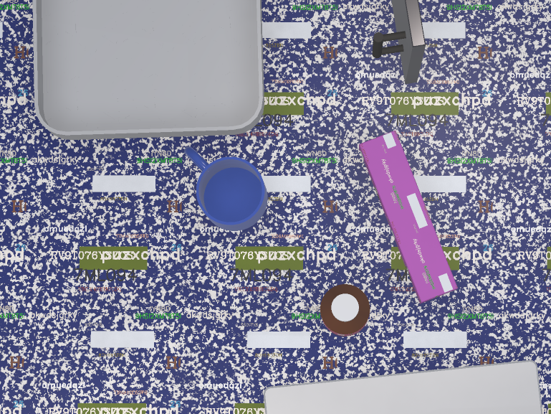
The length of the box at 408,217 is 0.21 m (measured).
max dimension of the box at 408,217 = 0.21 m
